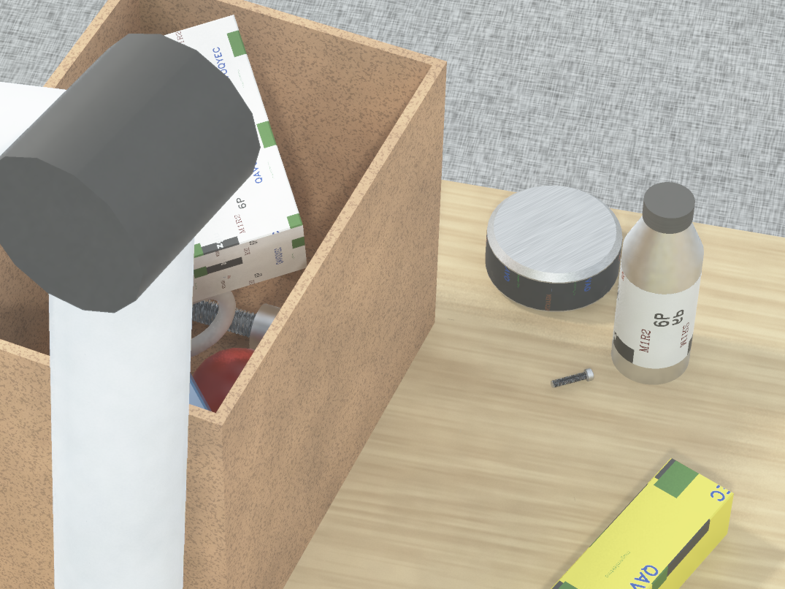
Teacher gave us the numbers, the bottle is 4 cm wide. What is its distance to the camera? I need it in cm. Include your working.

True size ≈ 4.0 cm (your figure)
Opposite edges: (619, 278), (699, 288)
Size in the image = √((699 − 619)² + (288 − 278)²) = 81 px
Focal length ≈ 3000 px
Depth = focal length × true size ÷ size in the image = 3000 × 4.0 ÷ 81 = 148.1 cm
